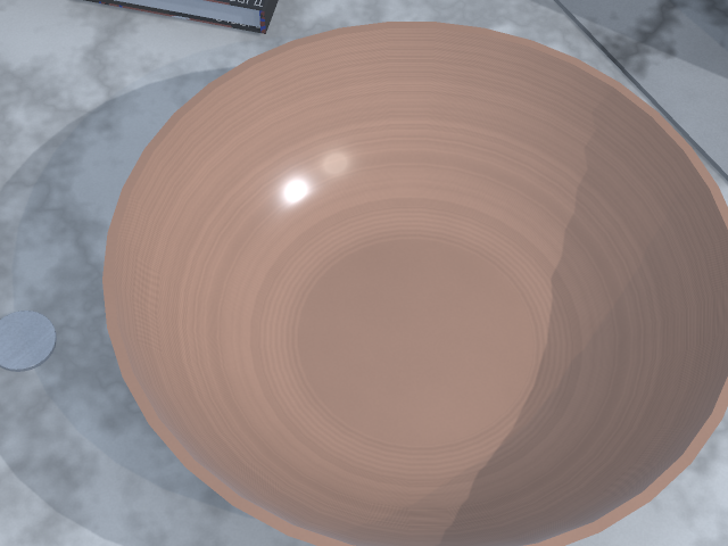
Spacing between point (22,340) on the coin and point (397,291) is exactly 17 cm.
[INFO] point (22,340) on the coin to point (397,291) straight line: 17 cm
